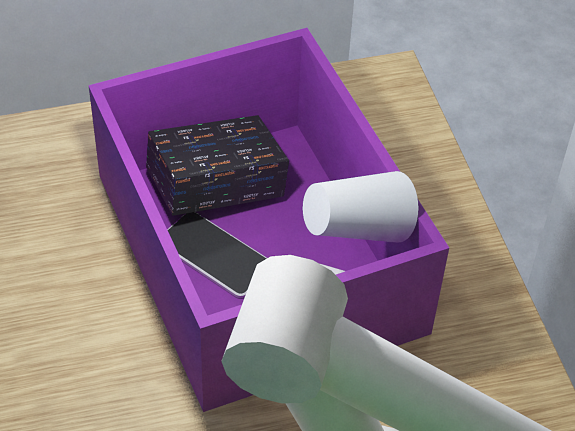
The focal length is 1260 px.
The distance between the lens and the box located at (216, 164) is 1.61 m.
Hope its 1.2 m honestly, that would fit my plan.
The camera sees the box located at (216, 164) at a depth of 1.61 m.
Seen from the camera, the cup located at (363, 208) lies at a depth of 1.42 m.
